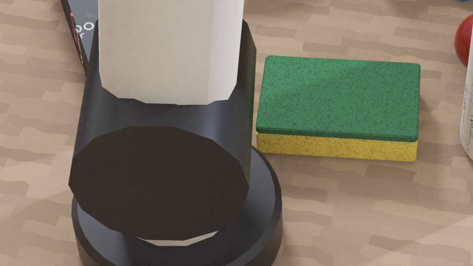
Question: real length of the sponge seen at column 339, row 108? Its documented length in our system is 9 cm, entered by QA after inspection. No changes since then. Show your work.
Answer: Physical span = 9.0 cm (as stated)
So the length is 9.0 cm.
